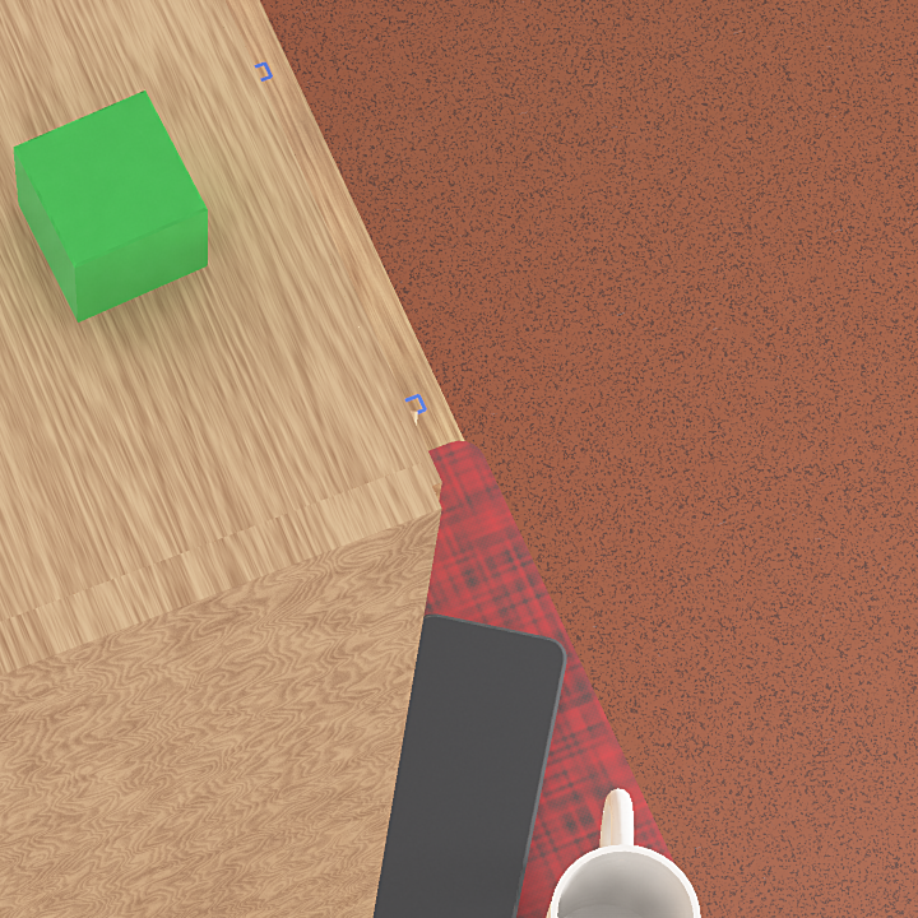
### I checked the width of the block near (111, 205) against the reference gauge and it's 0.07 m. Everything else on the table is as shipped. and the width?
0.07 m, as you mentioned.

